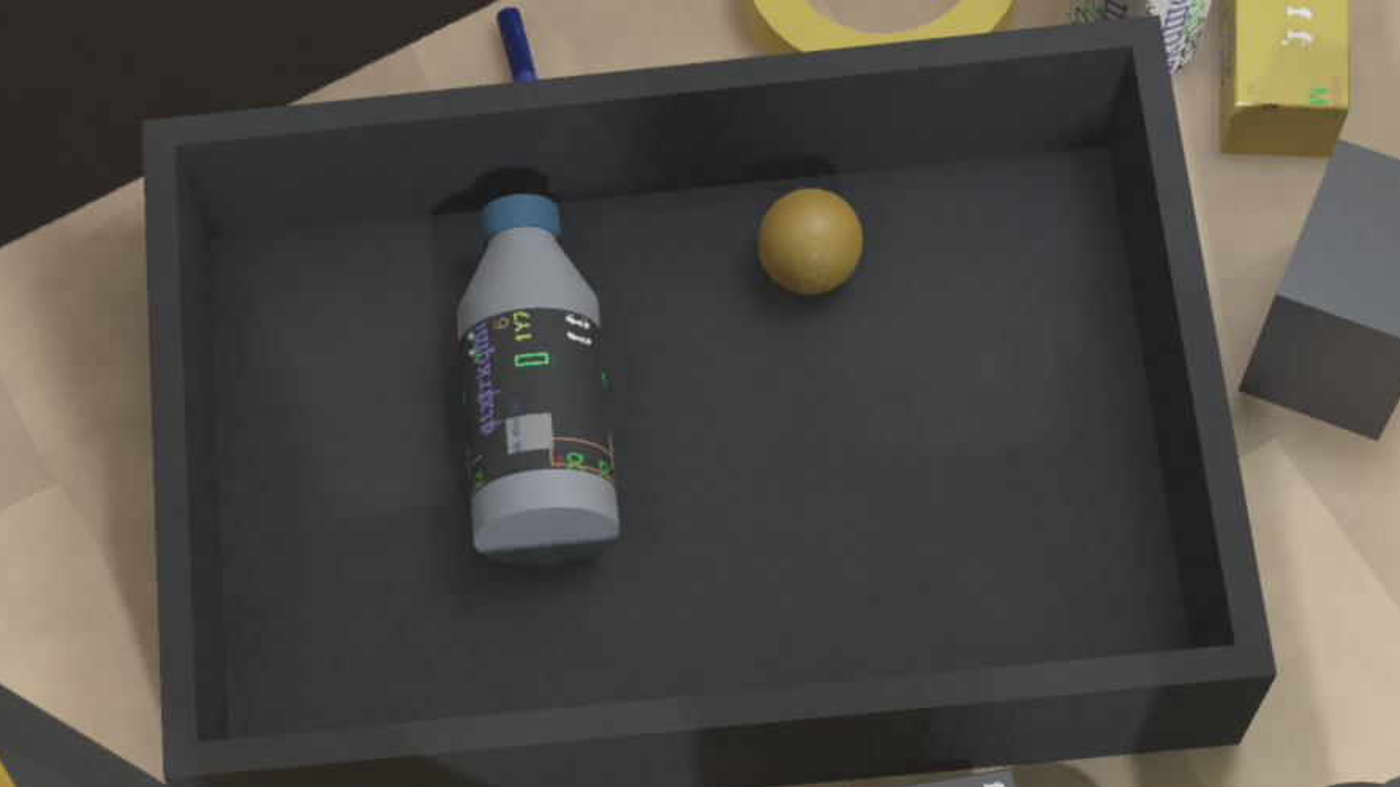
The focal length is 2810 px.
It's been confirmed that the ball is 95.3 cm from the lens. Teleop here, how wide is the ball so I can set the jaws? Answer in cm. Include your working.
Distance = 95.3 cm, as given
Edge pixels: (759, 240), (861, 240)
Apparent size = 861 − 759 = 102 px
Actual size = distance × apparent size ÷ focal length = 95.3 × 102 ÷ 2810 = 3.5 cm
